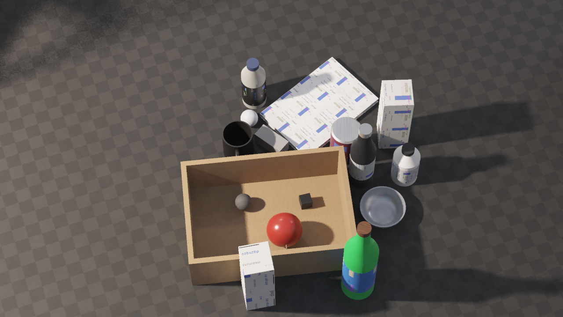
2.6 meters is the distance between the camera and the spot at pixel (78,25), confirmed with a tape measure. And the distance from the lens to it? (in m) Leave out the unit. 2.6
